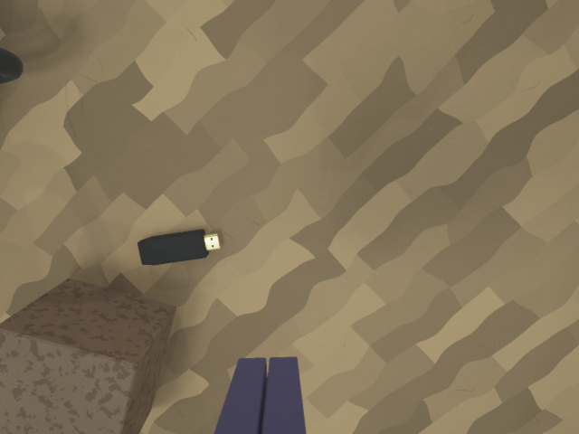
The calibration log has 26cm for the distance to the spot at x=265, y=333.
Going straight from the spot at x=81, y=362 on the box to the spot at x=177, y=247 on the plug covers 7.1cm.
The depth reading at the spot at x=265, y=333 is 26cm.
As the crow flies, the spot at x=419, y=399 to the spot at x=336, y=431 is 5.1cm.
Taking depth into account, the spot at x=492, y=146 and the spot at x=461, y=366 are 12.2cm apart.
